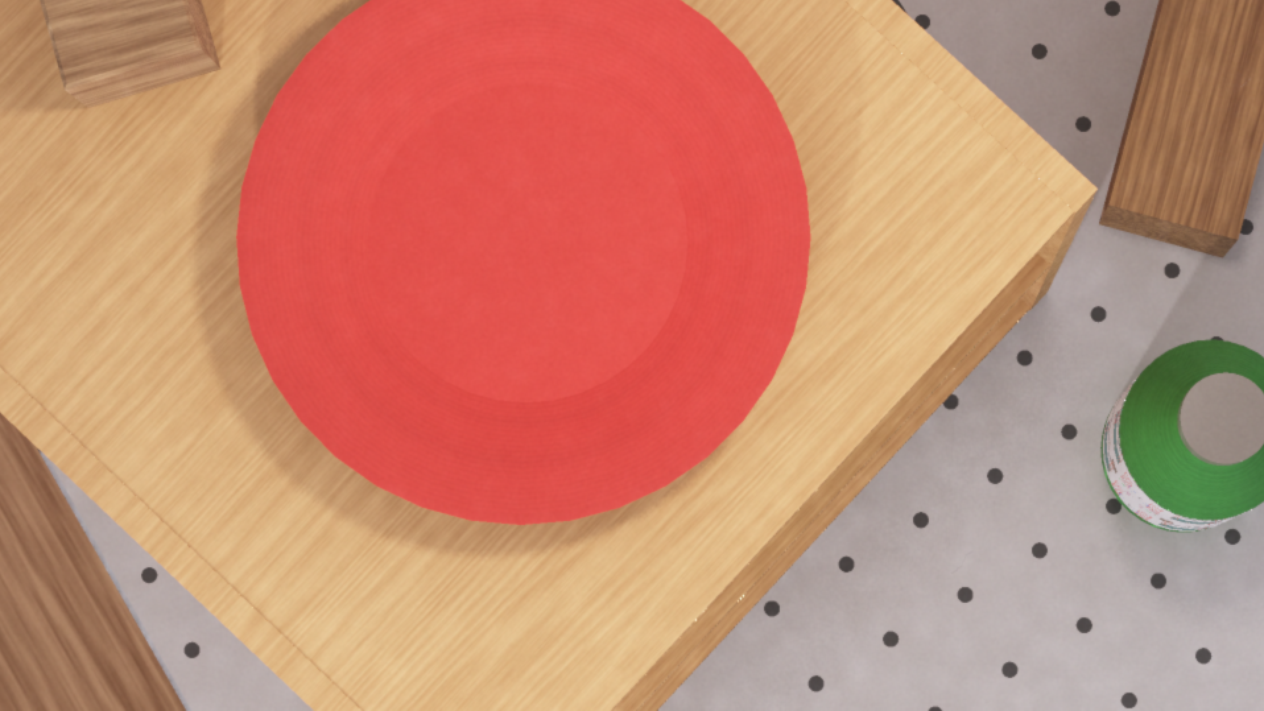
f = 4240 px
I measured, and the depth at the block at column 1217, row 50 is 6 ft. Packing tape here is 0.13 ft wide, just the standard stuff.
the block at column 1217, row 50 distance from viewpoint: 6 ft
